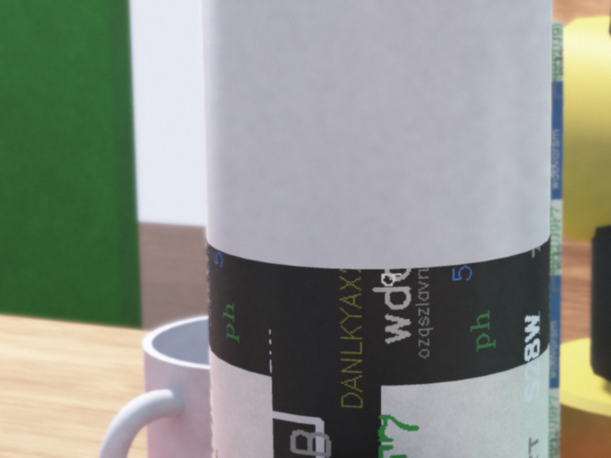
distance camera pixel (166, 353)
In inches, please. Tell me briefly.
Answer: Pixel (166, 353) sits 24.8 inches from the camera.
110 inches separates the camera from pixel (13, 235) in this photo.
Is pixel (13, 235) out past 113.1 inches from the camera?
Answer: No.
